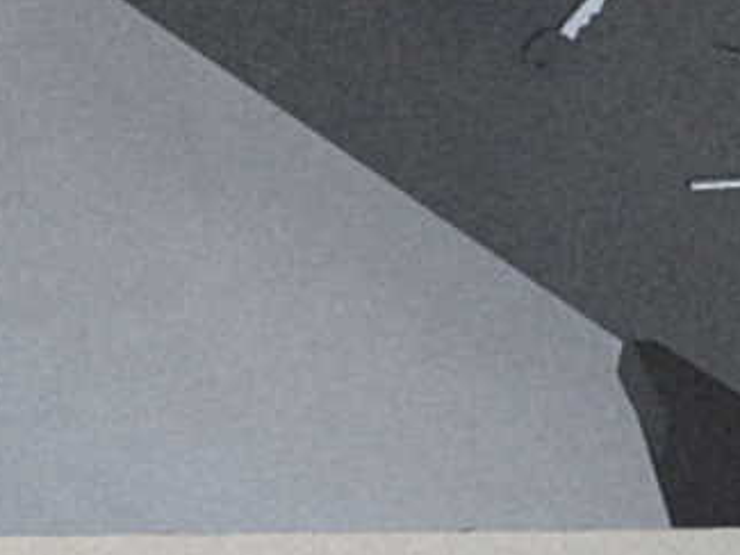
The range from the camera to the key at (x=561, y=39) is 0.407 metres.
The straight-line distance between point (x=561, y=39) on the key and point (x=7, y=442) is 0.391 metres.
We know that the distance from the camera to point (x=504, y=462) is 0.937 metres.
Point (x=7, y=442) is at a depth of 0.533 metres.
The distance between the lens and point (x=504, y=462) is 0.937 metres.
